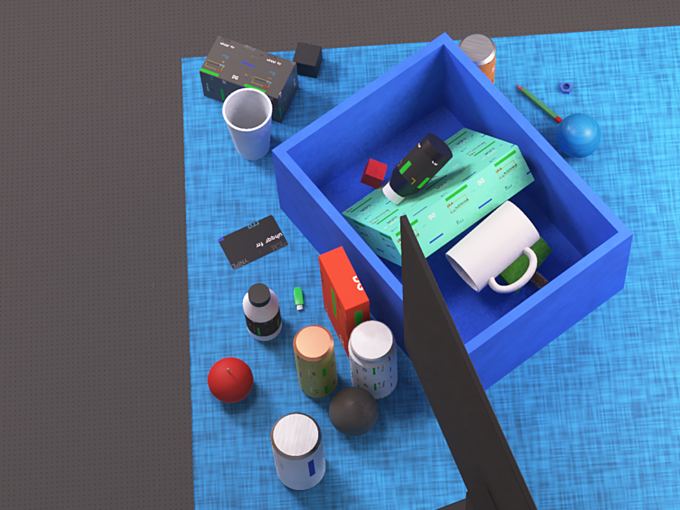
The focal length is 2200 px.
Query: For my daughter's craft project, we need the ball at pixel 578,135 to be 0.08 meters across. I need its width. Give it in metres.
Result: Maybe 0.06 meters.
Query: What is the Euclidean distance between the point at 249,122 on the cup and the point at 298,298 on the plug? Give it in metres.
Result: About 0.28 meters, straight-line.
